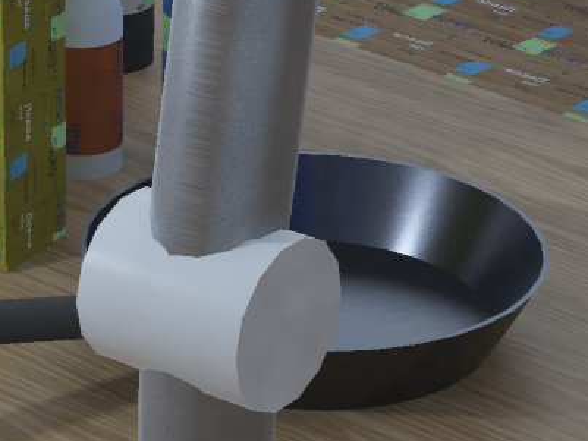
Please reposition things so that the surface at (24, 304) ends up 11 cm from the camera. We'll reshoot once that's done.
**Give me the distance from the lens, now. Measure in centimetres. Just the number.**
128.3

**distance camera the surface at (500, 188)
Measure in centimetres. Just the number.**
156

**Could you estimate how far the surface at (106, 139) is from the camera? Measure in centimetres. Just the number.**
154.8

